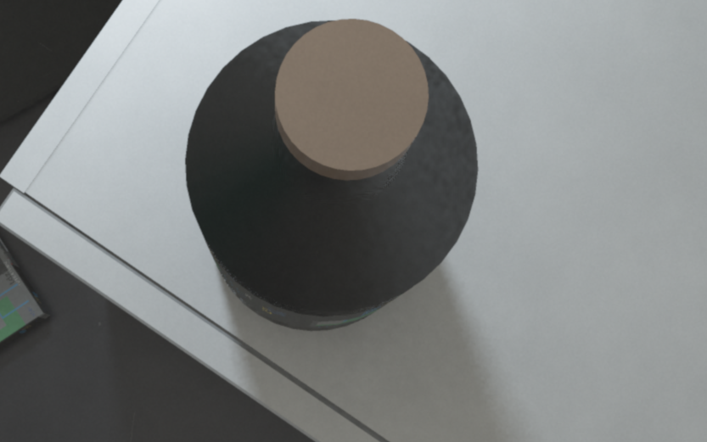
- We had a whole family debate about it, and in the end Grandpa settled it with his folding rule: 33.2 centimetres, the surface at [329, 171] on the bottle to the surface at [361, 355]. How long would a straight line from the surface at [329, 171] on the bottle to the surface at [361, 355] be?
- 33.2 centimetres
